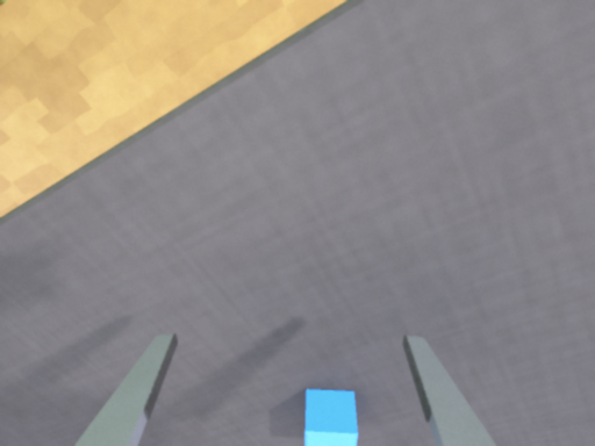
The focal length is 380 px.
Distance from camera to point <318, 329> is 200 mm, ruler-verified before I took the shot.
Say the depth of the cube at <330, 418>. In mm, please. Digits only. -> 209
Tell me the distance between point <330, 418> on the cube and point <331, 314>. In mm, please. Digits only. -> 63
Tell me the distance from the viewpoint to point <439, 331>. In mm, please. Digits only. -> 197
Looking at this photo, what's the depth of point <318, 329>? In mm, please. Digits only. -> 200
